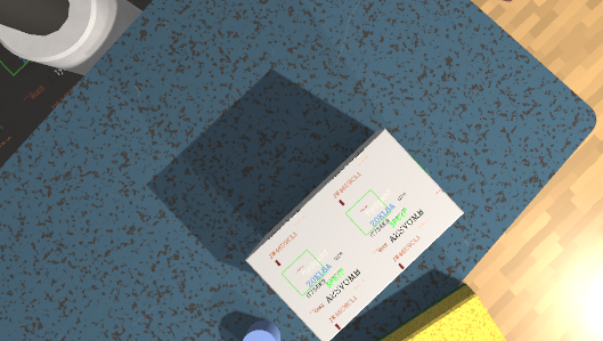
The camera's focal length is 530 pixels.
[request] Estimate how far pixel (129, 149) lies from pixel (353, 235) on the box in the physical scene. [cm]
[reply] 22.5 centimeters
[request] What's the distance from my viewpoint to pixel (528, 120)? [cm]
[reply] 45 centimeters
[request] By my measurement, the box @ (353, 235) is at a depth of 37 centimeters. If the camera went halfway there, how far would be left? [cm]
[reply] 18.5 centimeters
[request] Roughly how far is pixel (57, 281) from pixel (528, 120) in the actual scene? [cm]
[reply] 43.8 centimeters
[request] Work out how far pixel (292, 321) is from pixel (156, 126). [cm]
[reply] 20.9 centimeters
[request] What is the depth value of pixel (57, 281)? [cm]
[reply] 49.3 centimeters
